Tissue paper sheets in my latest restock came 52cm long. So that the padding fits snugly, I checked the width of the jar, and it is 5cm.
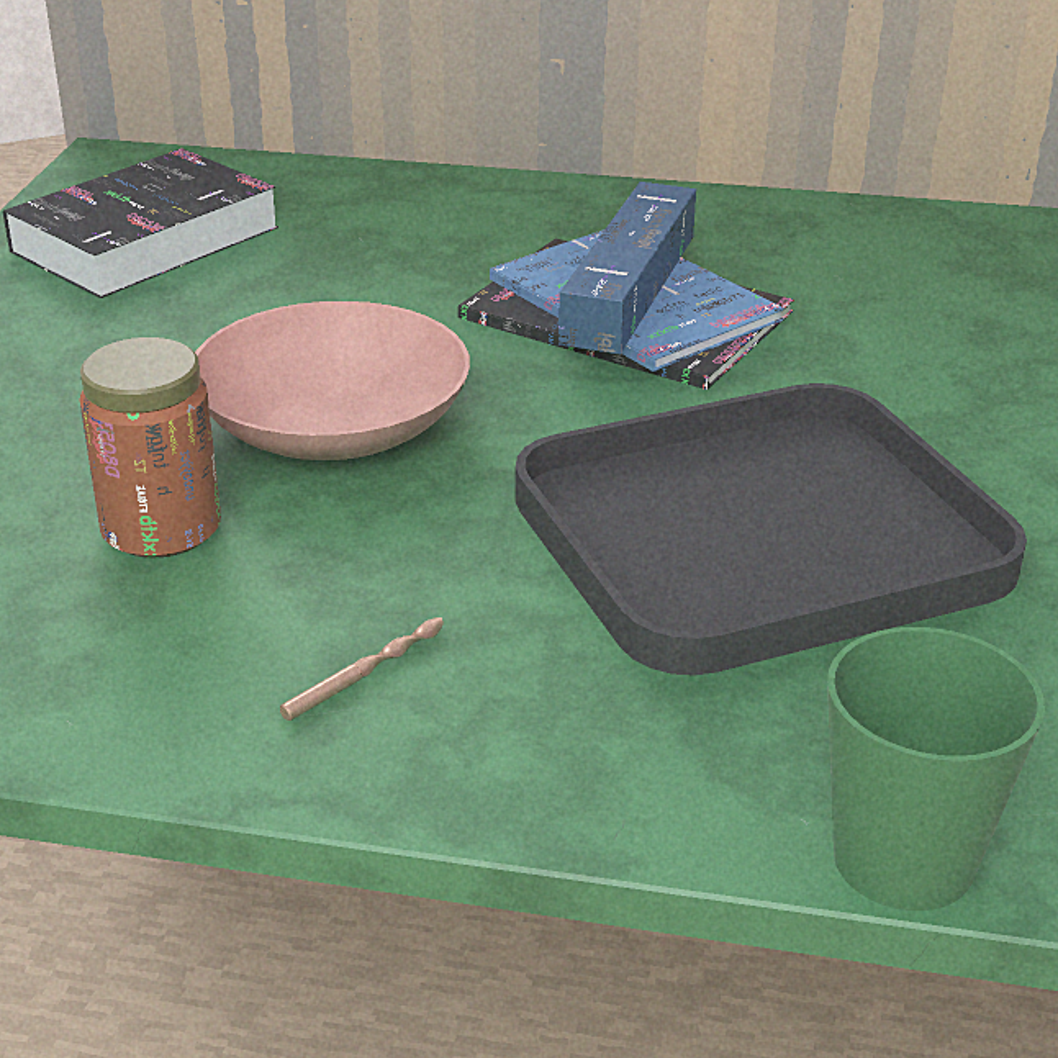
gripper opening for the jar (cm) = 5
